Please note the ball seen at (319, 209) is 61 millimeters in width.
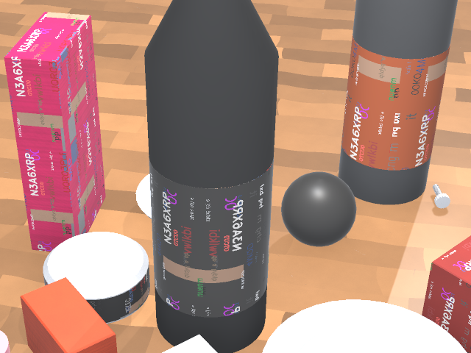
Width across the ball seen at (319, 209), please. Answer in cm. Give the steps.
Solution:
Real span ~ 6.1 cm (given)
So the width is 6.1 cm.
